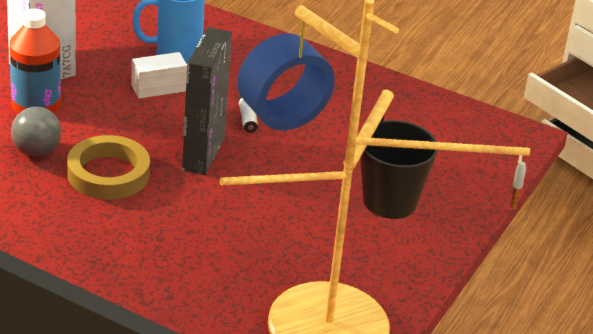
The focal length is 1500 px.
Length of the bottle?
Roughly 0.14 m.
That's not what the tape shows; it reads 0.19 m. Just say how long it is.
0.19 m.
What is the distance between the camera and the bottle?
Roughly 2.81 m.
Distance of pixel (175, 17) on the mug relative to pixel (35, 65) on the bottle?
Roughly 0.32 m.
